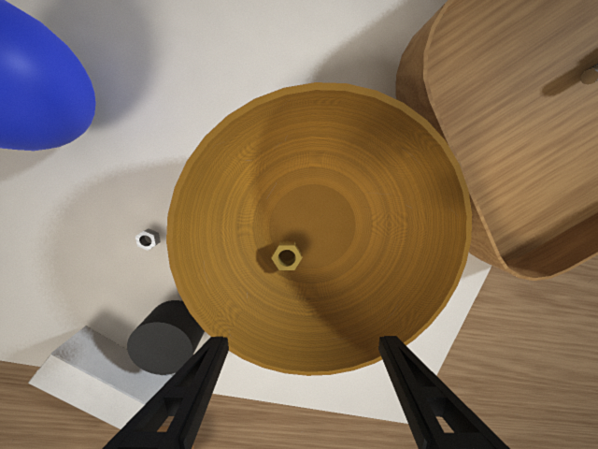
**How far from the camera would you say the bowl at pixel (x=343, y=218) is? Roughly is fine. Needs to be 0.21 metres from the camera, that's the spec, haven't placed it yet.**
0.17 metres

